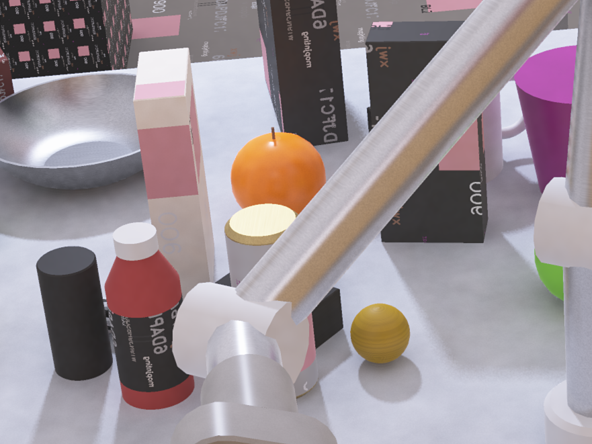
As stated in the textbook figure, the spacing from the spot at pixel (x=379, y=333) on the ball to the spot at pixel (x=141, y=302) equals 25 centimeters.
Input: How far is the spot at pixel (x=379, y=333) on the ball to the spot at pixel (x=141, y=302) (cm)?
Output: 25 centimeters.
